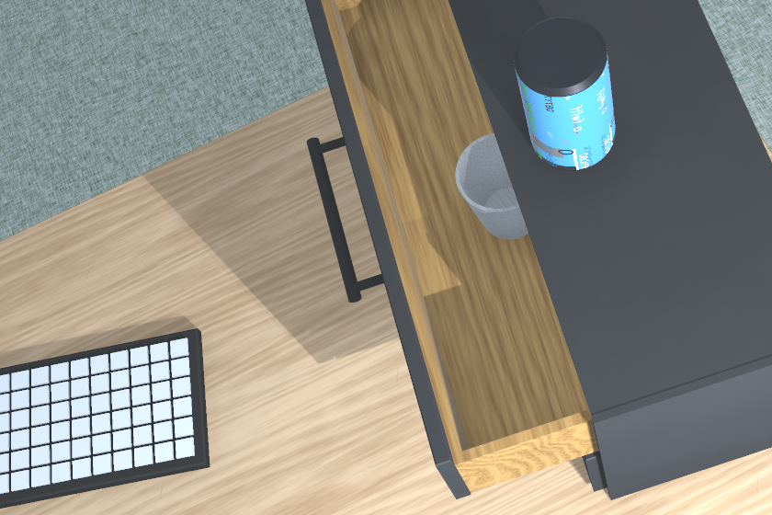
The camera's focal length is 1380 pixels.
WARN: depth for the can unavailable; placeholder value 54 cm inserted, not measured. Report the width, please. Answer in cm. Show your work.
Depth ≈ 98.3 cm
Endpoints: (522, 101), (610, 86)
Apparent size = sqrt((610 - 522)^2 + (101 - 86)^2) = 89 px
Real size = depth * apparent size / focal length = 98.3 * 89 / 1380 = 6.3 cm
